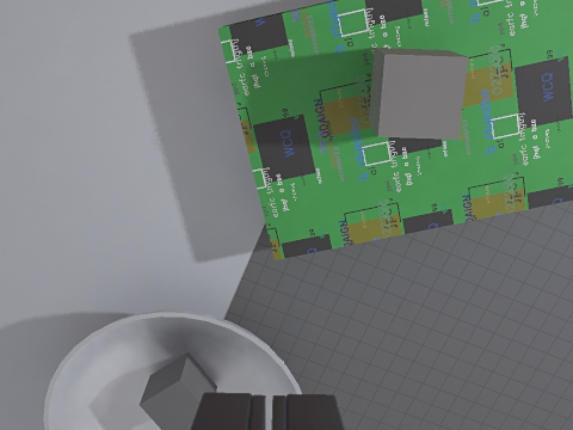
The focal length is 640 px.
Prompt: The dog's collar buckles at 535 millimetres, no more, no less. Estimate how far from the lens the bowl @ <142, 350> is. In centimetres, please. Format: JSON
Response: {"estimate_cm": 43.7}

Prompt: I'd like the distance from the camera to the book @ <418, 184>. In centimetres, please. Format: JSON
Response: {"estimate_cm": 36.9}

